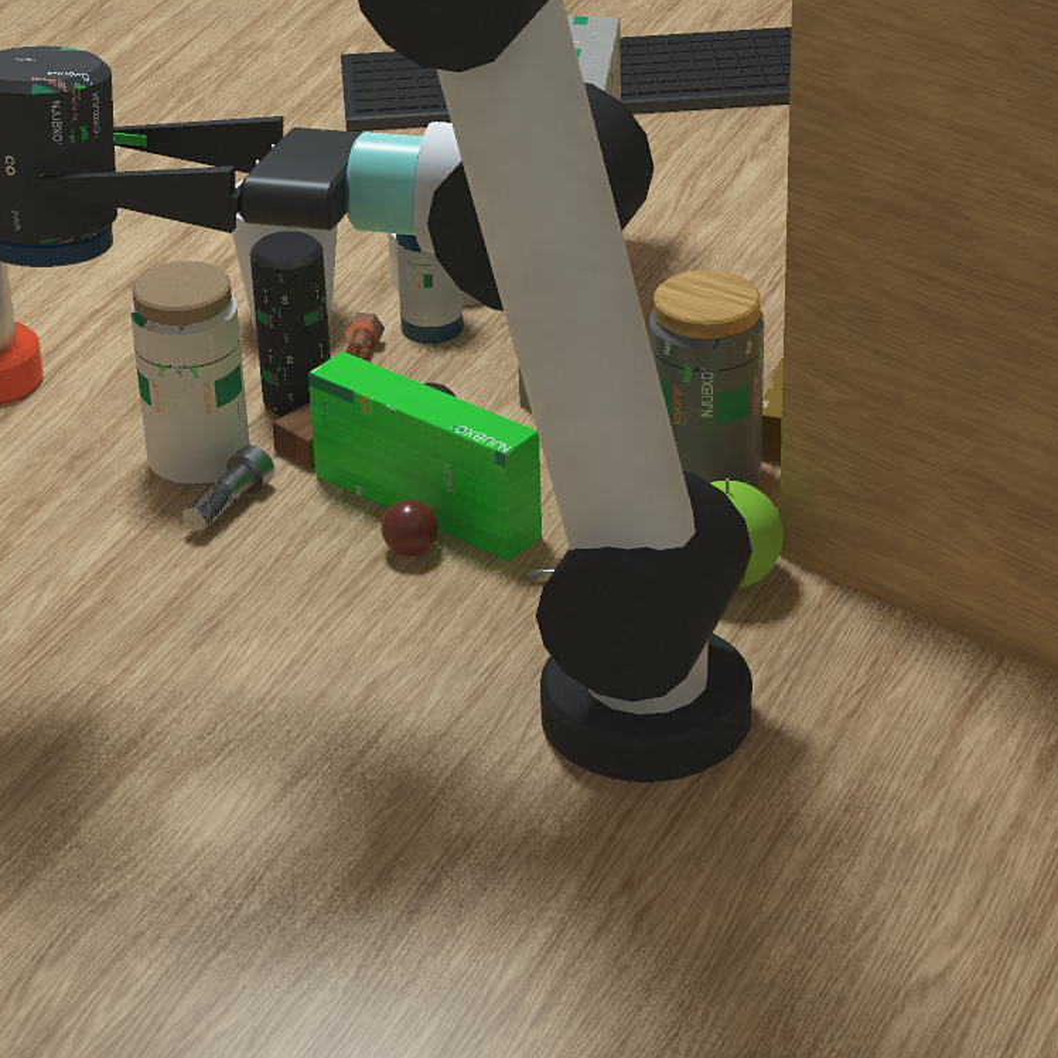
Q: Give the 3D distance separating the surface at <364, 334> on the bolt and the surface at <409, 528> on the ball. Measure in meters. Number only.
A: 0.28
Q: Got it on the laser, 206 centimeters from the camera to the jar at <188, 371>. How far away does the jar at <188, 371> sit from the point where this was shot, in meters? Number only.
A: 2.06
